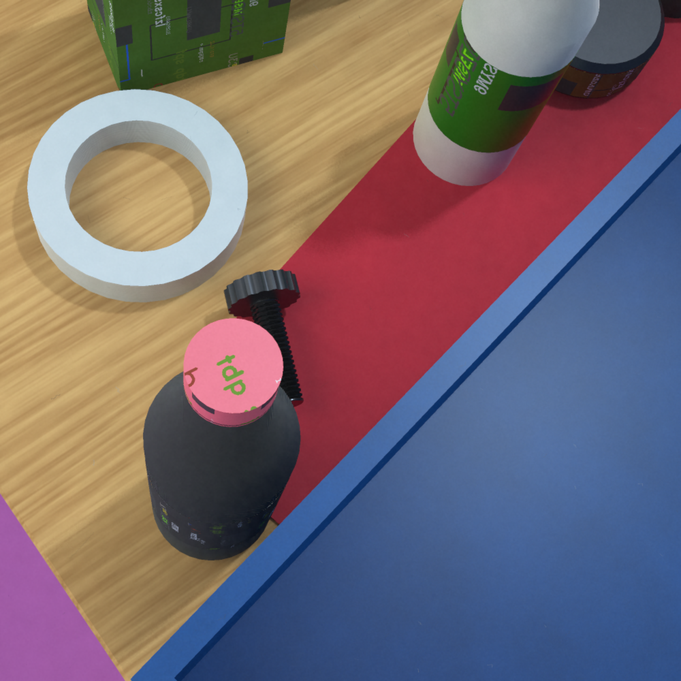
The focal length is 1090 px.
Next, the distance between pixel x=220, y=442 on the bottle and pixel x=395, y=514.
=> 21.2 cm
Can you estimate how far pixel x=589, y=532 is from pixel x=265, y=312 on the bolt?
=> 20.2 cm
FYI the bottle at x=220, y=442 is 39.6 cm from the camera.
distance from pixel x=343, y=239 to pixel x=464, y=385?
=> 11.4 cm
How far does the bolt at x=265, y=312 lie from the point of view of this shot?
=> 61 cm
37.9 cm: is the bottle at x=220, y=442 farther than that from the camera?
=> yes
